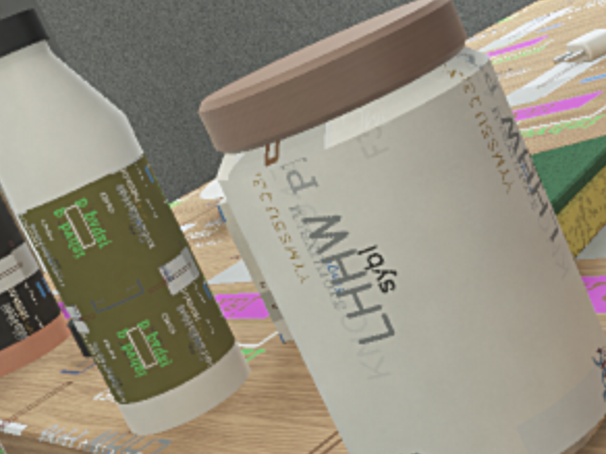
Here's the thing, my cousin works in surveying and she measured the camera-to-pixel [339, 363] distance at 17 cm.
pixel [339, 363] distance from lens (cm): 17
